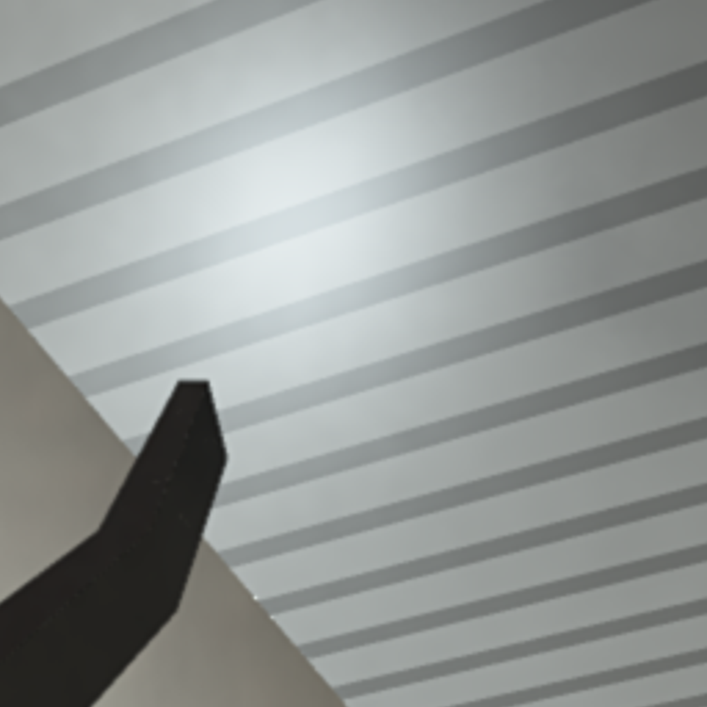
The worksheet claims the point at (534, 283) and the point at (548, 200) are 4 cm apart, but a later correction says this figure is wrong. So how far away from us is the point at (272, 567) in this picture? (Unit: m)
The point at (272, 567) has a depth from the camera of 0.41 metres.
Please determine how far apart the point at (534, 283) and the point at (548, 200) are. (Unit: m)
Straight-line distance, the point at (534, 283) to the point at (548, 200): 0.031 metres.
